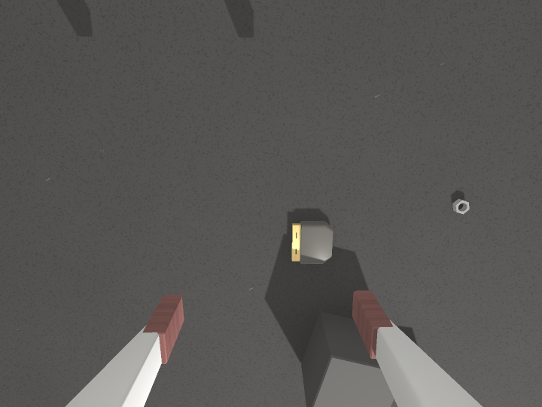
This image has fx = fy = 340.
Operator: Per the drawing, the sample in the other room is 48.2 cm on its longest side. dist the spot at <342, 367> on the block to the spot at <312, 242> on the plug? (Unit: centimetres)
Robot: 8.8 cm.
